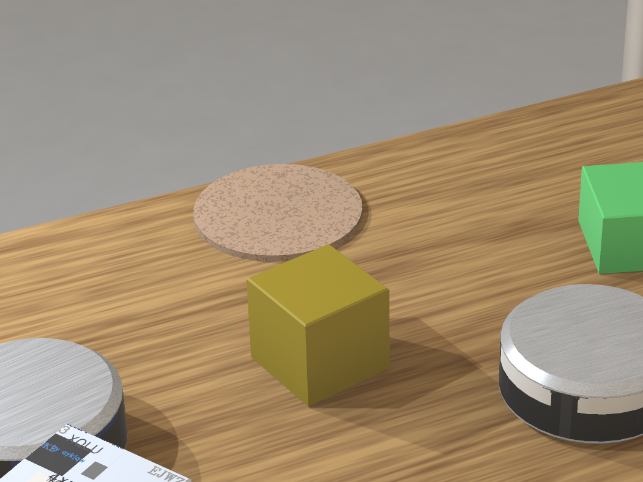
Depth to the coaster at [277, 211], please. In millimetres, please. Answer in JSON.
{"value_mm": 969}
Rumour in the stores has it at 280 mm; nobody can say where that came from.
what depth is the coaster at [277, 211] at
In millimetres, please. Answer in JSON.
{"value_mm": 969}
